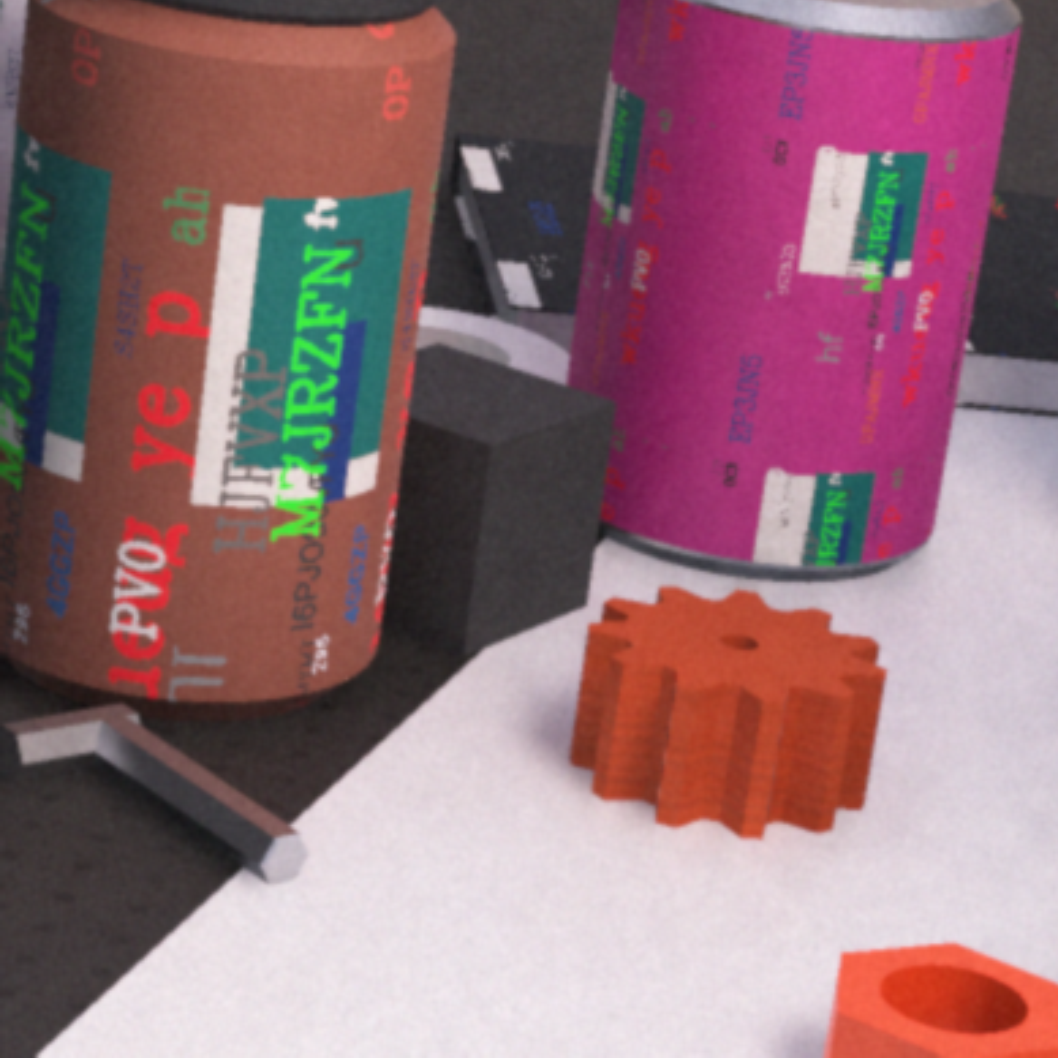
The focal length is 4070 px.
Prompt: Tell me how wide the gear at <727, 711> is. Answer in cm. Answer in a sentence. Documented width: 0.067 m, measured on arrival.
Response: No need to estimate: it's 6.7 cm.

